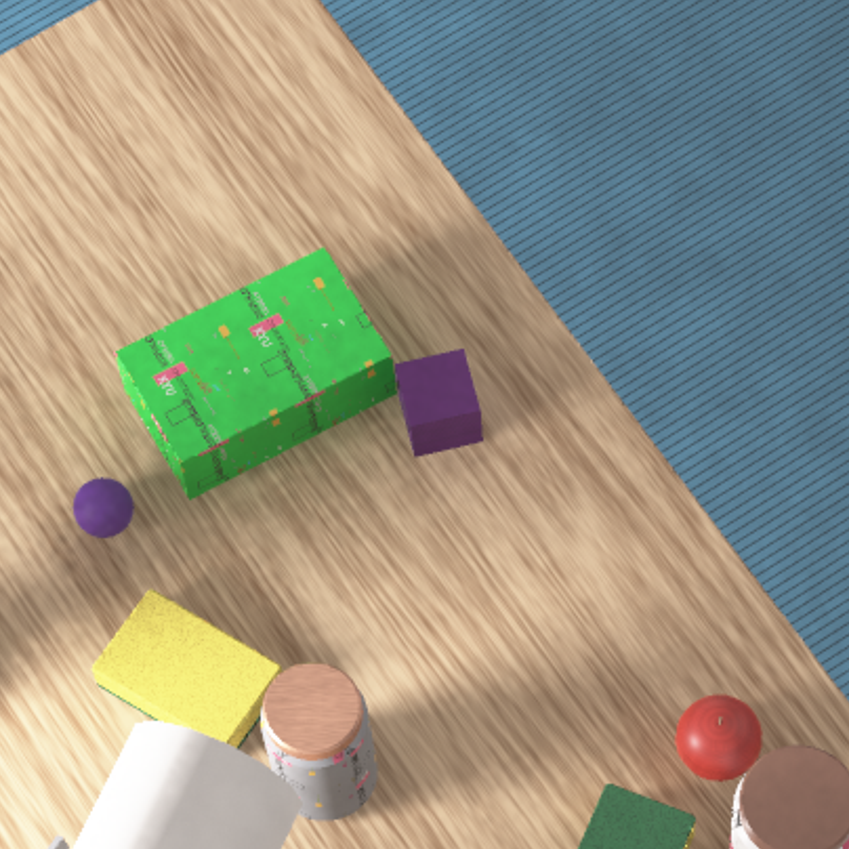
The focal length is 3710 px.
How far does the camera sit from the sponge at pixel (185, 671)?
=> 2.58 m
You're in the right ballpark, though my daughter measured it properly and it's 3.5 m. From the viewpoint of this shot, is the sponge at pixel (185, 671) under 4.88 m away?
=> Yes
